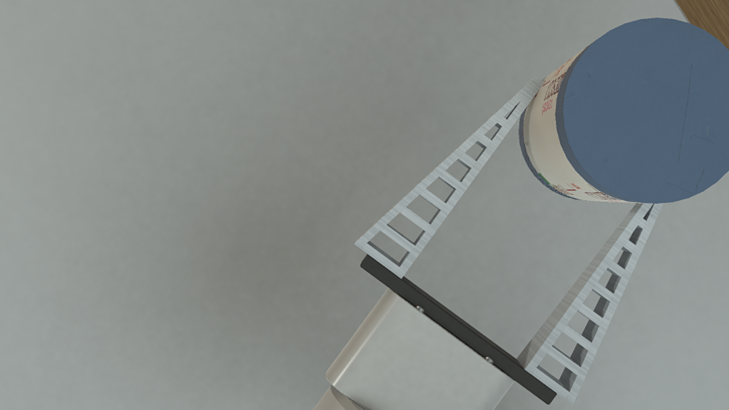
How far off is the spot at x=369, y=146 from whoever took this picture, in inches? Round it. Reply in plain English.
Relative to the camera, the spot at x=369, y=146 sits at a depth of 24 inches.
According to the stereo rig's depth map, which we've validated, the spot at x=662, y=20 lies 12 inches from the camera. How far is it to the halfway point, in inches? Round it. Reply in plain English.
That would be 6 inches.
